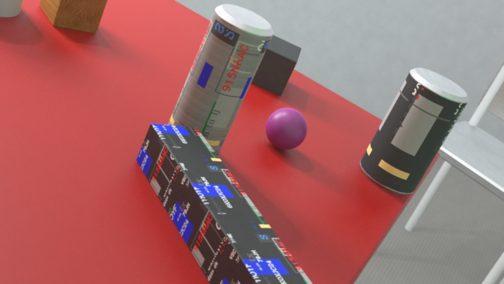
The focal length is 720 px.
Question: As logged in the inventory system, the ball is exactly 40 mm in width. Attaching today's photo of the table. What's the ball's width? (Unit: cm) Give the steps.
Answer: True size = 4.0 cm (given)
There's nothing to calculate: the width is 4.0 cm.
